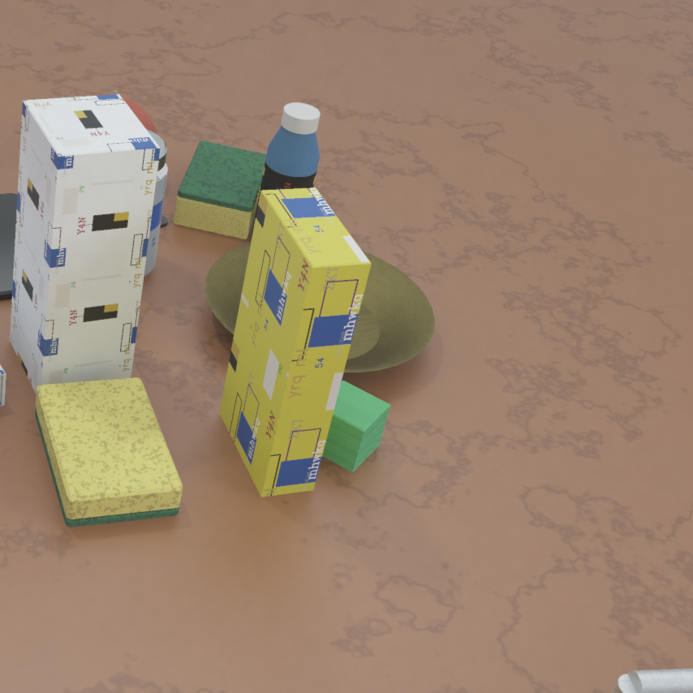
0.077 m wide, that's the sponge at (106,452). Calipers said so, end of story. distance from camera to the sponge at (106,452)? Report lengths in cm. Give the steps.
Actual size = 7.7 cm (as stated)
Endpoints: (50, 466), (162, 435)
Size in the image = √((162 - 50)² + (466 - 435)²) = 116 px
Focal length ≈ 1260 px
Depth = focal length · actual size / size in the image = 1260 · 7.7 / 116 = 83.6 cm
